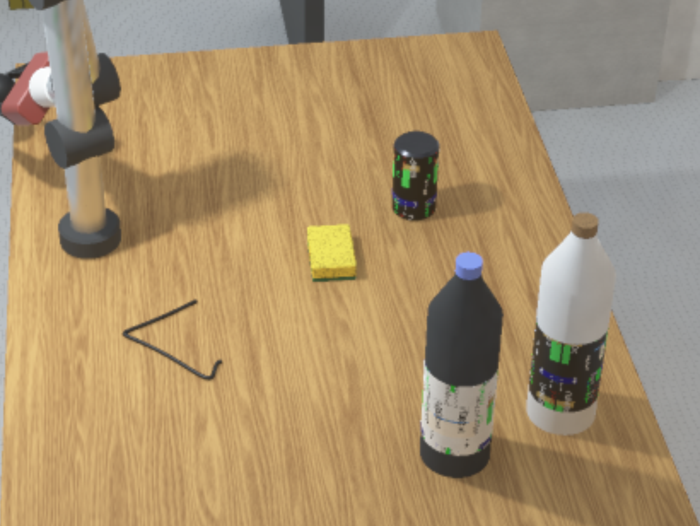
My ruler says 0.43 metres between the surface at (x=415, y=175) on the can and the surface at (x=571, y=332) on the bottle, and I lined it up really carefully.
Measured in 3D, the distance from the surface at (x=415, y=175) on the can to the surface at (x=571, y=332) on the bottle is 0.43 metres.
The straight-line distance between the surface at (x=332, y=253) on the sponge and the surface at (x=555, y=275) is 0.42 metres.
